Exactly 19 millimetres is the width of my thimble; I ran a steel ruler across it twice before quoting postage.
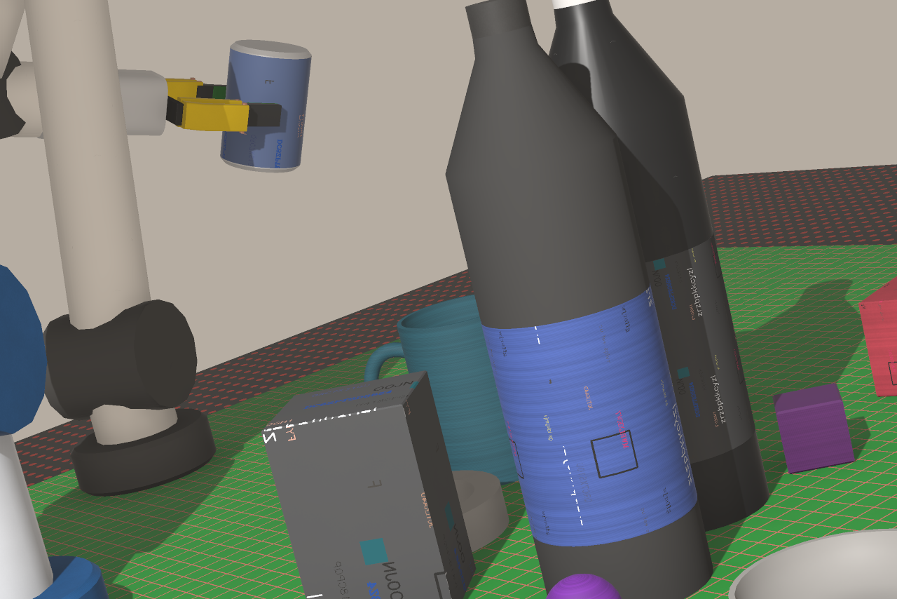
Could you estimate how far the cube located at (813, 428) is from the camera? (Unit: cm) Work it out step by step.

Physical span ≈ 3.8 cm
Edges: (780, 435), (846, 422)
Apparent span = √((846 - 780)² + (435 - 422)²) = 67 px
Focal length ≈ 1820 px
Distance from the camera = focal length × physical span / apparent span = 1820 × 3.8 / 67 = 103.2 cm
